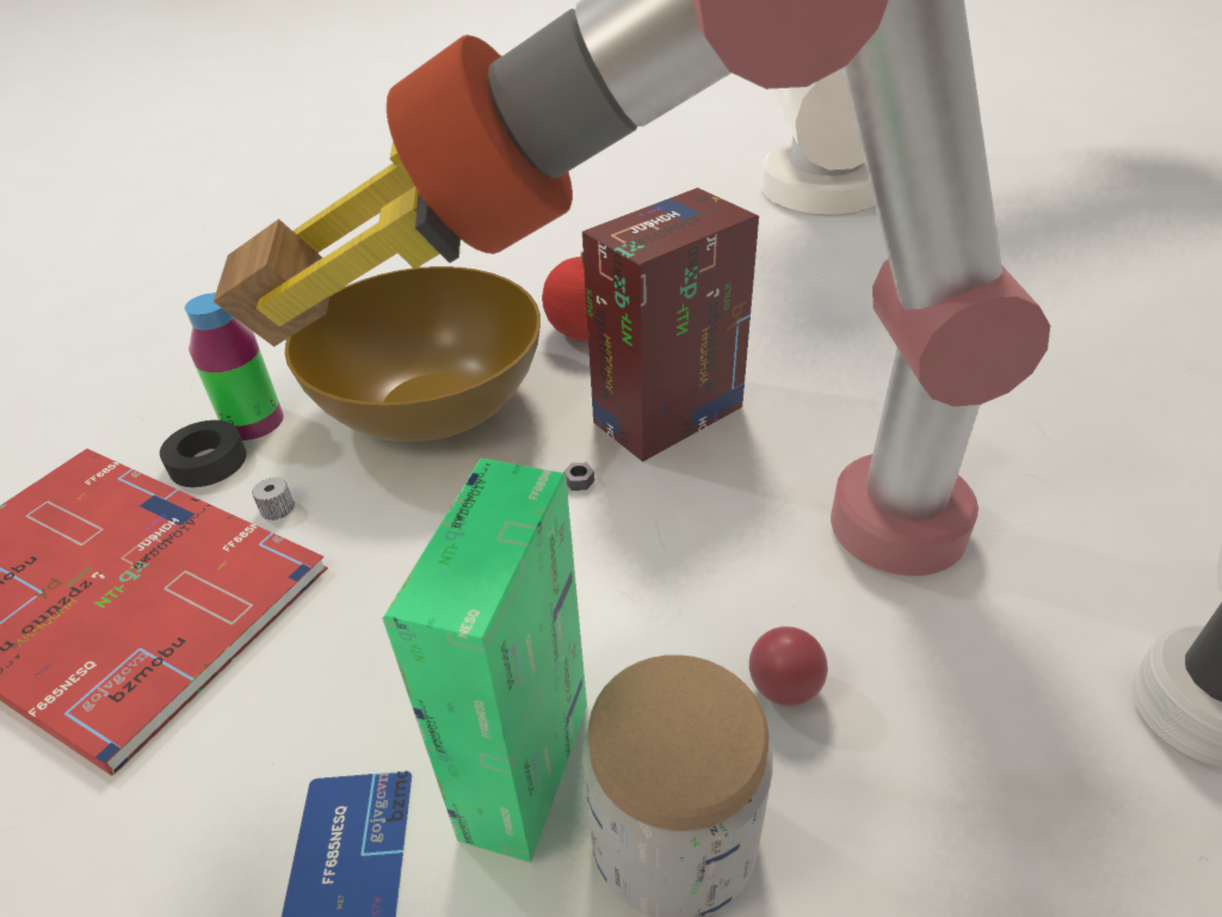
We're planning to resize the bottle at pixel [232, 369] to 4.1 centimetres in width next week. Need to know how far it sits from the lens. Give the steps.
Real size ≈ 4.6 cm
Edge pixels: (201, 378), (260, 353)
Size in the image = √((260 - 201)² + (378 - 353)²) = 64 px
Focal length ≈ 840 px
Depth = focal length × real size / size in the image = 840 × 4.6 / 64 = 60.4 cm
